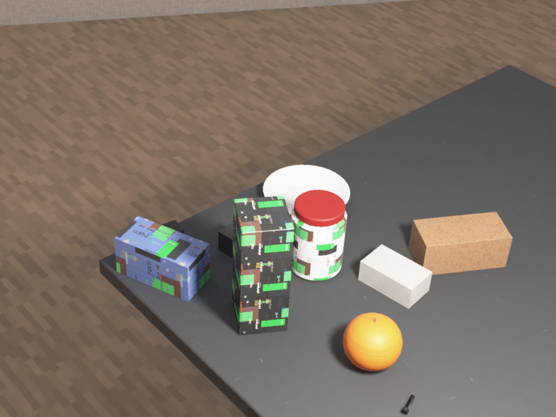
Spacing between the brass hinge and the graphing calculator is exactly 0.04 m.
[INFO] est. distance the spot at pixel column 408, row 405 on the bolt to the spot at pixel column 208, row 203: 1.55 m
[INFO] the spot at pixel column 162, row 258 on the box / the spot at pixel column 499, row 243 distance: 0.52 m
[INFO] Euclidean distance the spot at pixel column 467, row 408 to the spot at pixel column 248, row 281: 0.34 m
